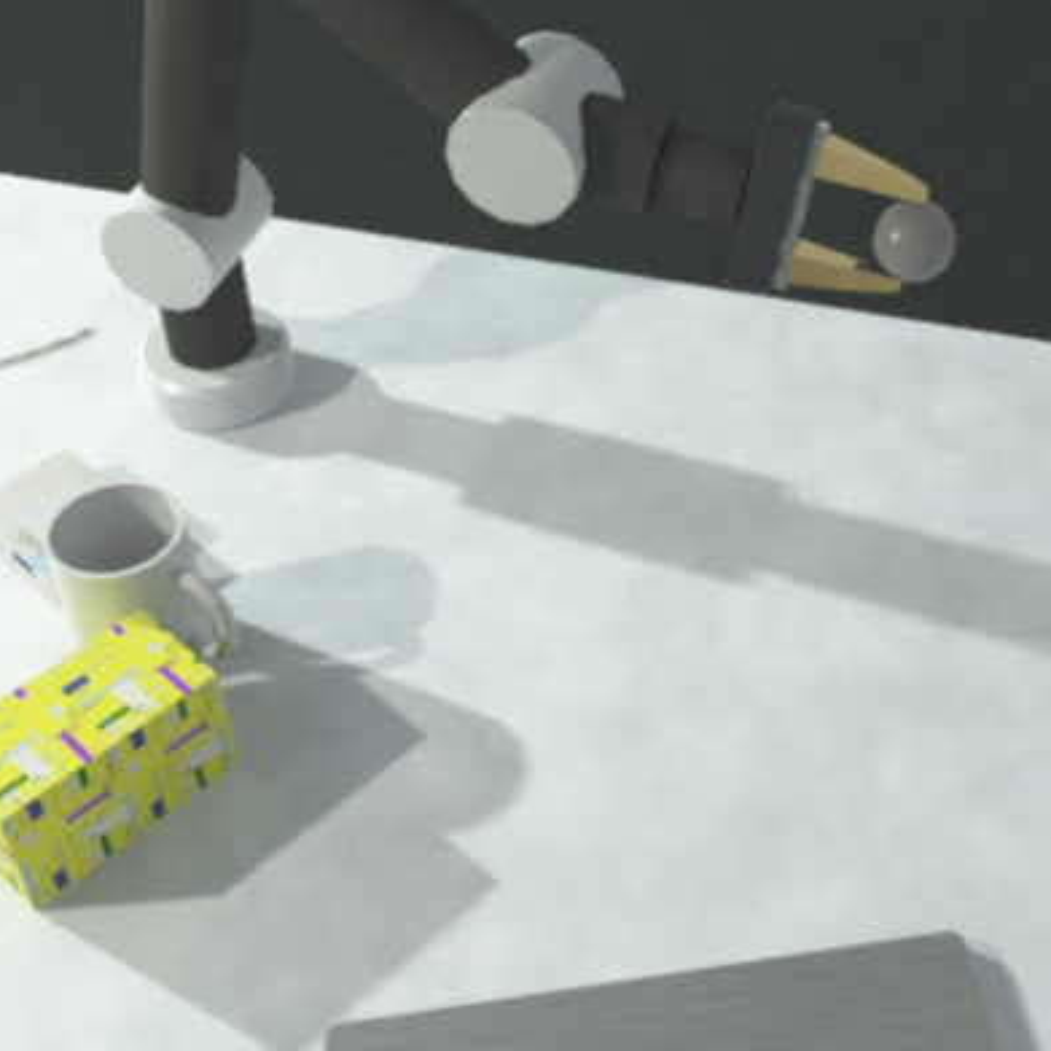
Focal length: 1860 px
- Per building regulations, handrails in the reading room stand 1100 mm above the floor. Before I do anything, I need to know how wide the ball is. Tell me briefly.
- 40 mm wide.
